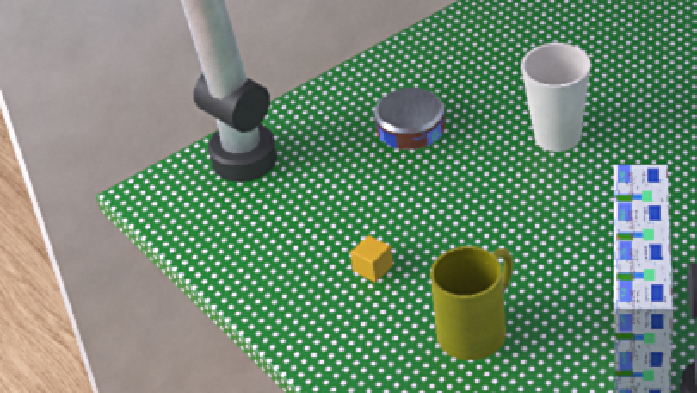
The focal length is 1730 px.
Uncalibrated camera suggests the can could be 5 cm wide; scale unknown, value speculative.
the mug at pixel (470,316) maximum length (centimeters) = 12
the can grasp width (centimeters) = 8
